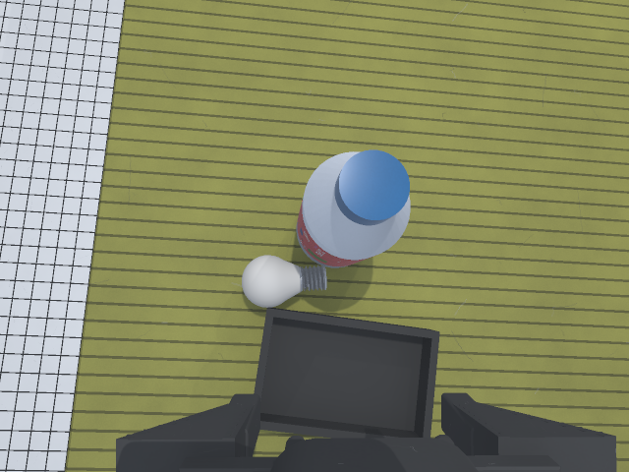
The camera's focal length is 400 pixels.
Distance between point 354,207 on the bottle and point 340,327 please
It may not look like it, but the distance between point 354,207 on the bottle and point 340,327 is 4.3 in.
4.3 in
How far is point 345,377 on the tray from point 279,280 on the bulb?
2.7 in
